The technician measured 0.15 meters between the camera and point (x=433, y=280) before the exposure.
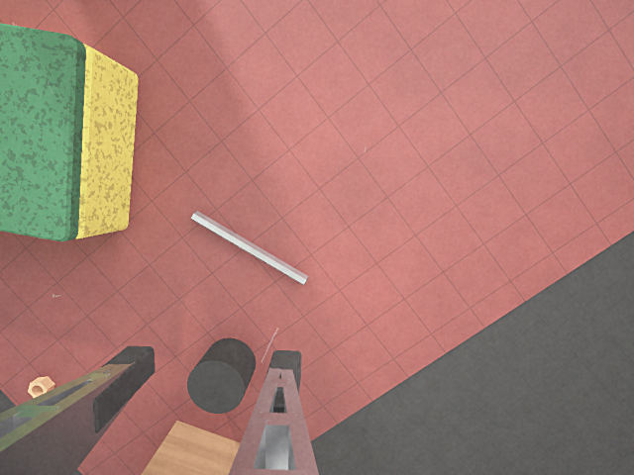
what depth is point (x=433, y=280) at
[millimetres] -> 150 mm.
